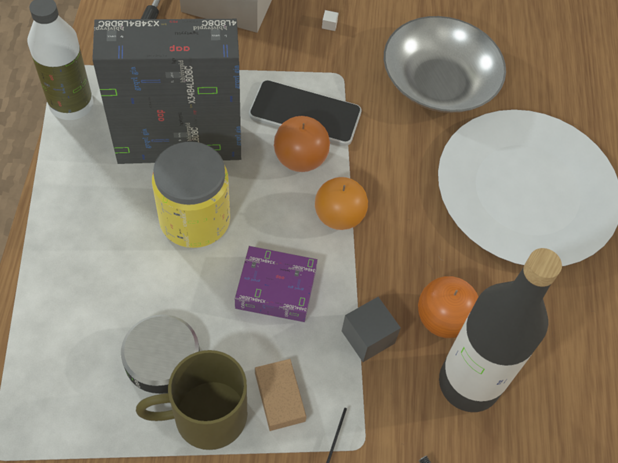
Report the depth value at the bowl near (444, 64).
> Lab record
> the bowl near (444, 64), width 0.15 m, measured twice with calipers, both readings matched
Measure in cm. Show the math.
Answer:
Physical size = 15.0 cm (given)
Edge pixels: (384, 64), (505, 64)
Apparent size = 505 - 384 = 121 px
Focal length ≈ 850 px
Distance from the camera = focal length * physical size / apparent size = 850 * 15.0 / 121 = 105.4 cm
